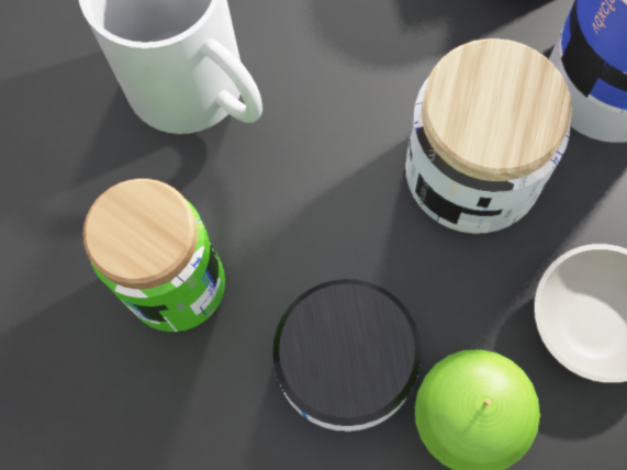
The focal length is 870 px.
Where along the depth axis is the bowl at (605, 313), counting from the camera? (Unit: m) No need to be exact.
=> 0.52 m
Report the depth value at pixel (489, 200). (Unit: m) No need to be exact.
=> 0.48 m
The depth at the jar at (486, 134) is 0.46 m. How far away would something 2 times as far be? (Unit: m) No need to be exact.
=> 0.92 m
